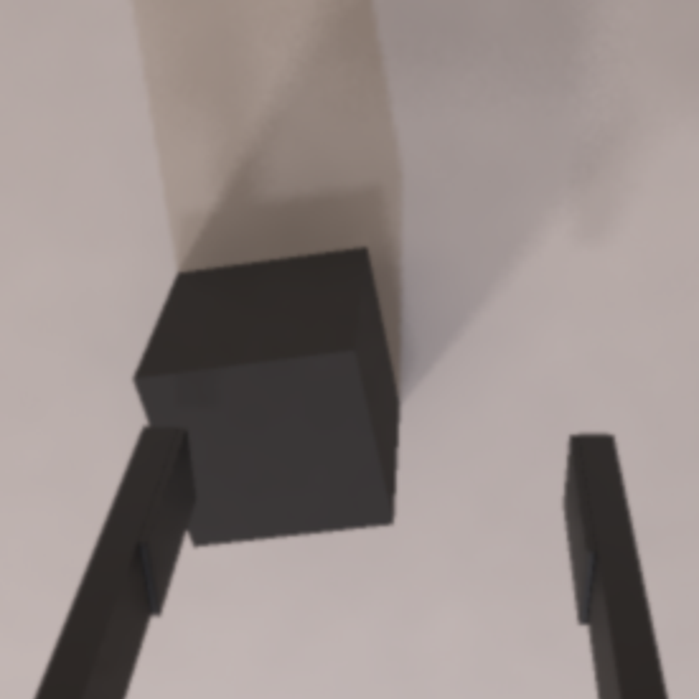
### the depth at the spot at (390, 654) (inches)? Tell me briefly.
Depth: 11.3 inches.

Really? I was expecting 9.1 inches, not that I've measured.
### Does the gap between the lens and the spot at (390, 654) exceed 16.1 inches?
no

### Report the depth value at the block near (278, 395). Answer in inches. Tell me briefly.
It's about 7.8 inches away.

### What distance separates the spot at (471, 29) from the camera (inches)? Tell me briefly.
I'd say 7.9 inches.

